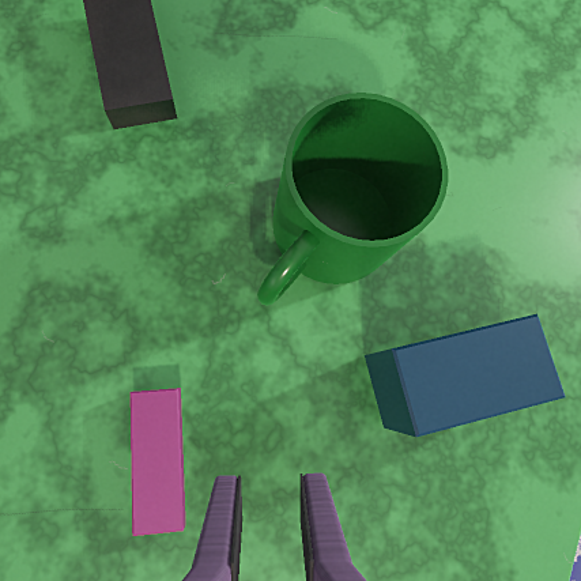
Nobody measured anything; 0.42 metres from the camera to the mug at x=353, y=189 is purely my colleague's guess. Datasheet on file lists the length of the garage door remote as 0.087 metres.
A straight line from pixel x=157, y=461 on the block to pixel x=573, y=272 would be 0.28 metres long.
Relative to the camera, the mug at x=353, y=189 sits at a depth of 0.3 metres.
